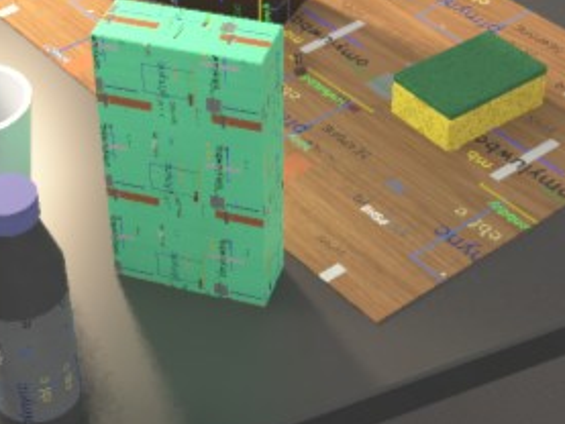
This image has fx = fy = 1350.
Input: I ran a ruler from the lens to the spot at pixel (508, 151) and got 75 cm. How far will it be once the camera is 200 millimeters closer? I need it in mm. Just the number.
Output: 550
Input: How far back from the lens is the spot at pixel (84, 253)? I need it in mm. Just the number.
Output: 689
